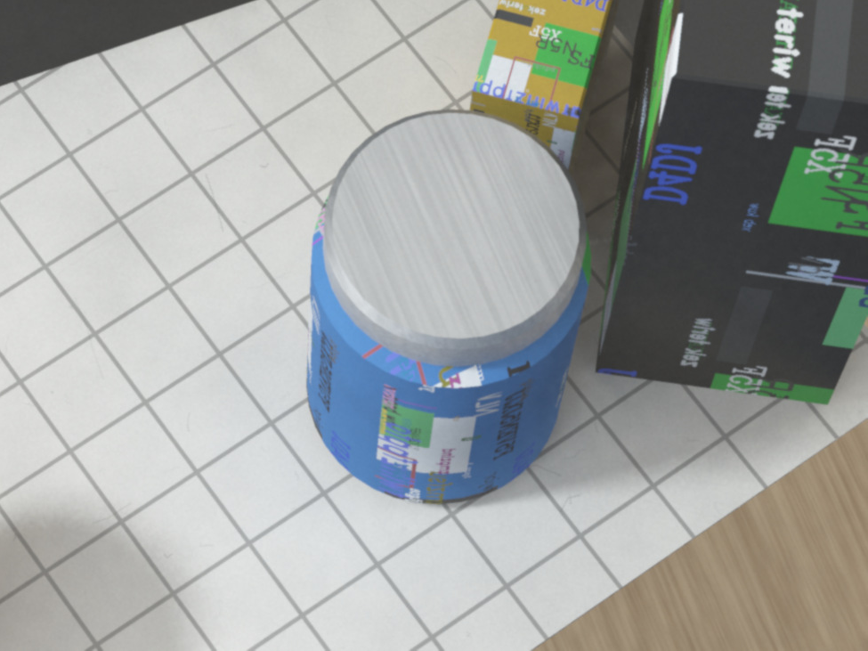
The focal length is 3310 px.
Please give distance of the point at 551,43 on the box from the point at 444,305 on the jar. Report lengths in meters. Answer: 0.093 m
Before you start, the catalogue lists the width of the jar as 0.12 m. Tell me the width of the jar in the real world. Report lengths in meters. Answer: 0.12 m
